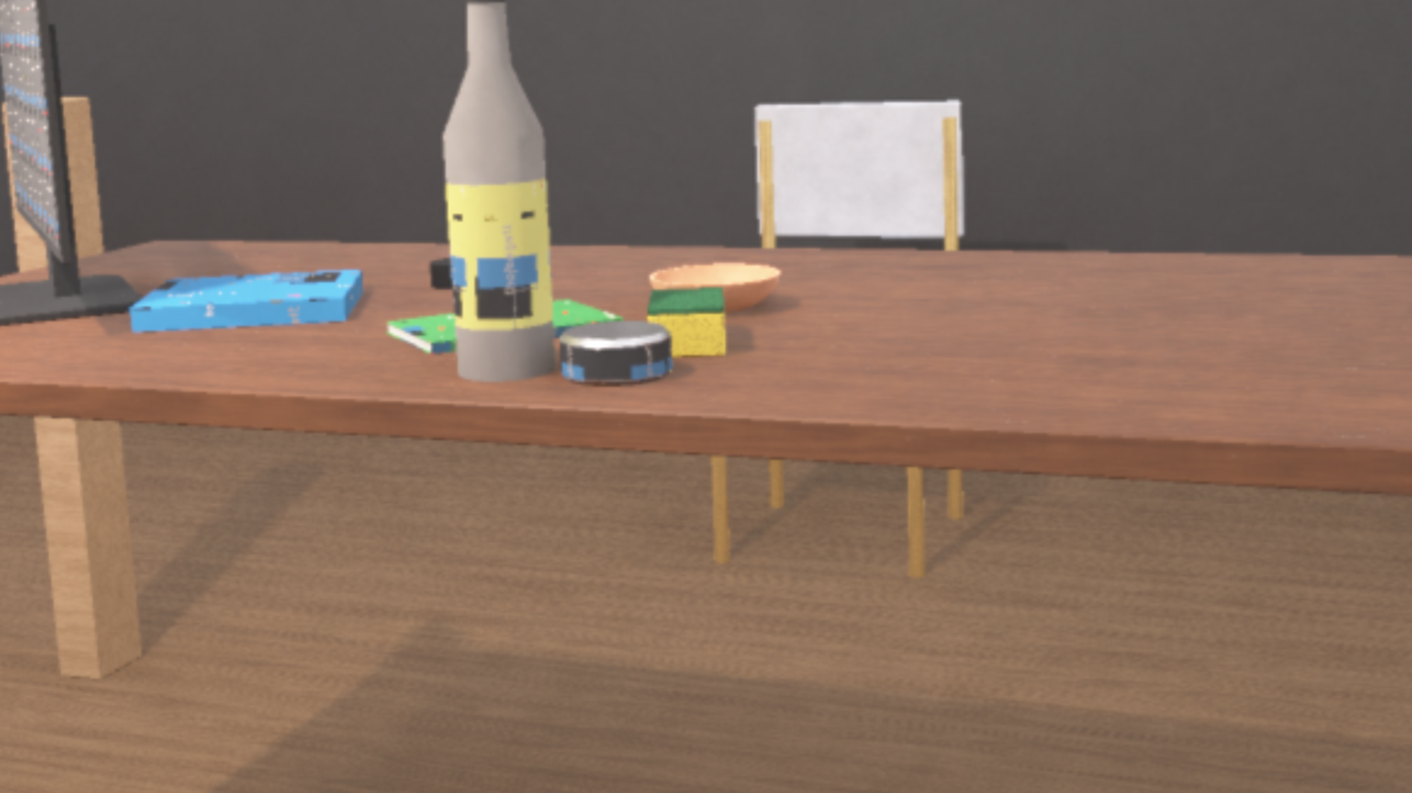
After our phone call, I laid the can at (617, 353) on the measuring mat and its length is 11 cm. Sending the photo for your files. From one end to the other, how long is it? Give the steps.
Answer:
Real span ≈ 11.0 cm (your figure)
No estimate is needed, so the answer is 11.0 cm.
